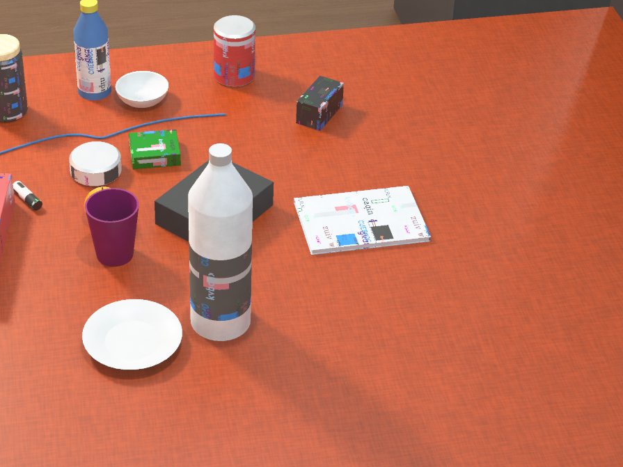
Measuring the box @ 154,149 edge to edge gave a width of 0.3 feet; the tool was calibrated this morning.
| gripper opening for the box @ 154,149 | 0.3 feet. |
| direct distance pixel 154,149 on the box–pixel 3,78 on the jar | 1.1 feet. |
